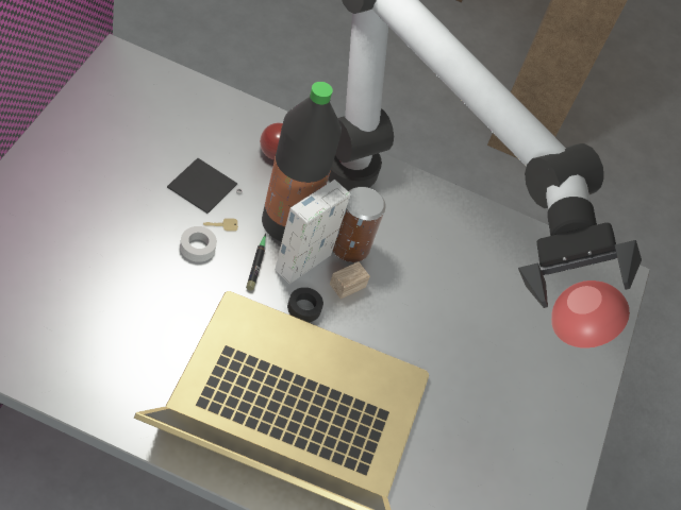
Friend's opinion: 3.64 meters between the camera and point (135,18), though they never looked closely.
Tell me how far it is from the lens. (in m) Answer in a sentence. The depth of point (135,18) is 3.04 meters.
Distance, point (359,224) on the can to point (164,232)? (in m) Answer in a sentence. The direct distance between point (359,224) on the can and point (164,232) works out to 0.31 meters.
